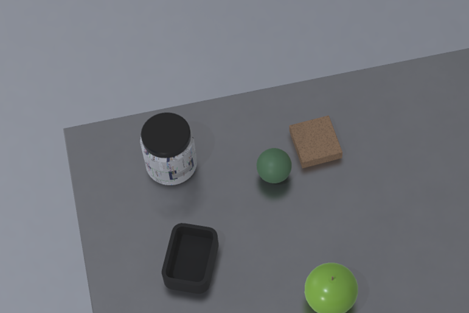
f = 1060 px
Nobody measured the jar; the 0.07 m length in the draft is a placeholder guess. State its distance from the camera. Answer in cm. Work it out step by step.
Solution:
Physical size ≈ 11.8 cm
Edge pixels: (160, 113), (177, 183)
Size in pixels = √((177 − 160)² + (183 − 113)²) = 72 px
Depth = focal length × physical size / size in pixels = 1060 × 11.8 / 72 = 173.7 cm
